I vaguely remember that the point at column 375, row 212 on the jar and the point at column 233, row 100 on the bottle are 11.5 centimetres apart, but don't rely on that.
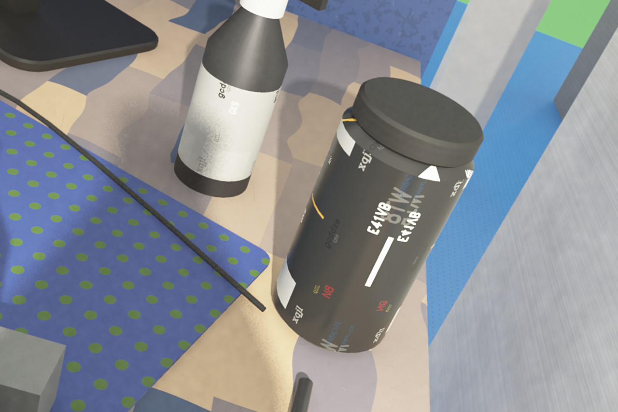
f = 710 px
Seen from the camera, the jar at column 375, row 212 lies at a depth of 36.5 centimetres.
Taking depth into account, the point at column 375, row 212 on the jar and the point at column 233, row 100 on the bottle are 15.7 centimetres apart.
